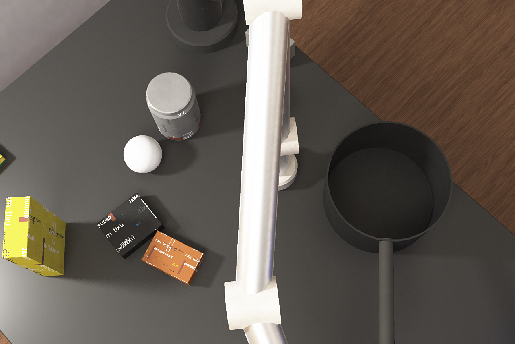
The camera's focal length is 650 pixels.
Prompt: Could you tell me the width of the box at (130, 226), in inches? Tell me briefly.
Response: The box at (130, 226) has a width of 3.4 inches.

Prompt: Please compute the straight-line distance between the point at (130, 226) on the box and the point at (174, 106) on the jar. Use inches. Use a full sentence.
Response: The 3D distance between the point at (130, 226) on the box and the point at (174, 106) on the jar comes to 8.7 inches.

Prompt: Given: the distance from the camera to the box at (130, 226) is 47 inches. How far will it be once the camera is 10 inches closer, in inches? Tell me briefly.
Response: It works out to 37 inches.

